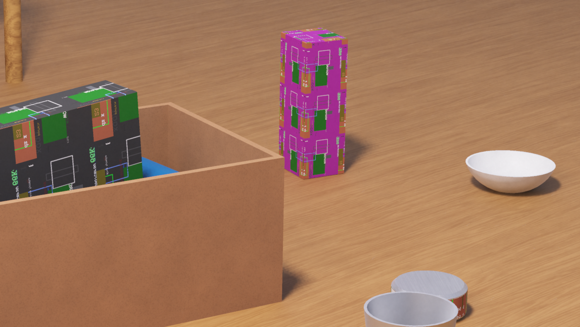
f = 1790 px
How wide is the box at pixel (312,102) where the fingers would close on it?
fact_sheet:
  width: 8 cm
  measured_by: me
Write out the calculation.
Physical span = 8.0 cm, as given
So the width is 8.0 cm.
